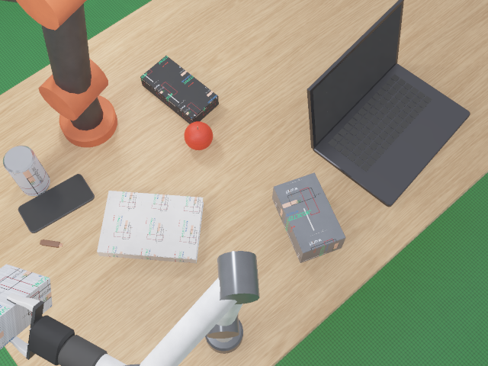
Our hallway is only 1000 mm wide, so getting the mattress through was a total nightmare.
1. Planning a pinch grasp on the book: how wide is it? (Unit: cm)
15
